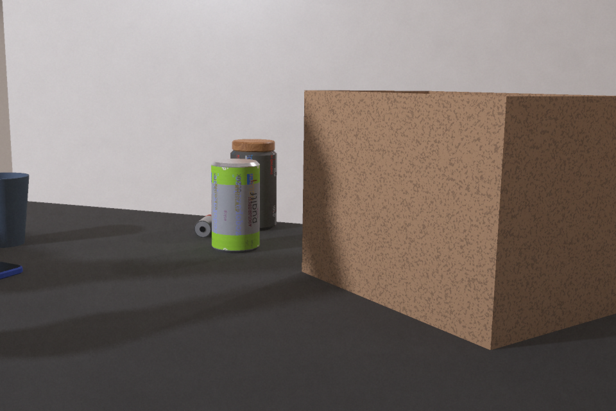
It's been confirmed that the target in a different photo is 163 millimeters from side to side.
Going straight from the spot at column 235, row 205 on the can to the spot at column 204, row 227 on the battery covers 121 millimeters.
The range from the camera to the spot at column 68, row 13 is 1522 millimeters.
